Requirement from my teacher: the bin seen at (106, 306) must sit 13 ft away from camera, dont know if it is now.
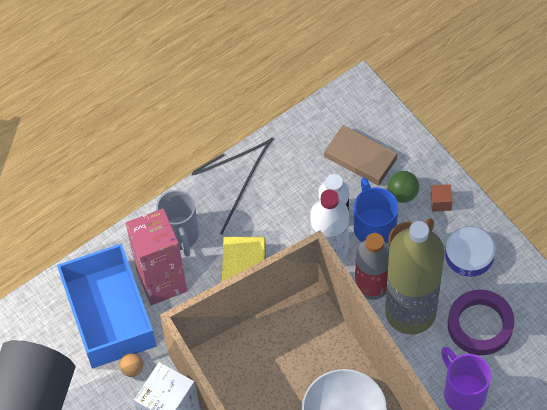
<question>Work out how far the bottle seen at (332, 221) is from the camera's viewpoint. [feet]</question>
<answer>9.5 ft</answer>
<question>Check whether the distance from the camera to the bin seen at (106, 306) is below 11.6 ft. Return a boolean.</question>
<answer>true</answer>
